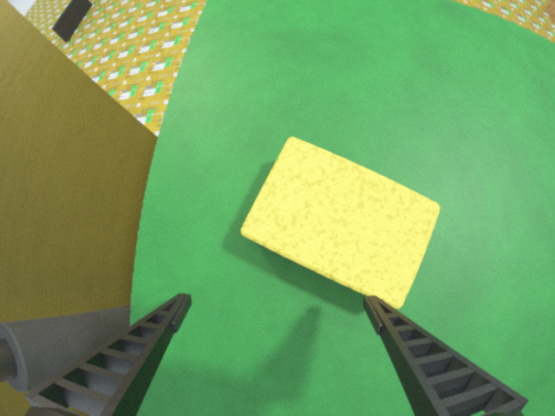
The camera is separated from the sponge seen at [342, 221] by 148 mm.
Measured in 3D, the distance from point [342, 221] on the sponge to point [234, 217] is 79 mm.
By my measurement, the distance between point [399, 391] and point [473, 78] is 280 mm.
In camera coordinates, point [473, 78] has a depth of 192 mm.
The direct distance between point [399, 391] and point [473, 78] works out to 280 mm.
